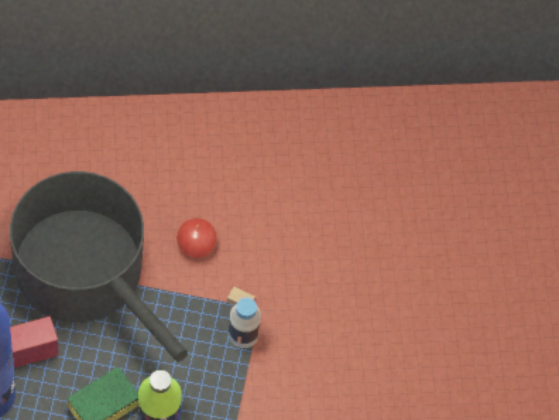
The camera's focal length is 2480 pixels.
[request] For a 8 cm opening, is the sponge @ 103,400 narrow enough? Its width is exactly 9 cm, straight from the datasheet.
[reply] nope
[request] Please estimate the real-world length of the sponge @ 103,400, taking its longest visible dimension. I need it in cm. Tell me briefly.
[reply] 13 cm.
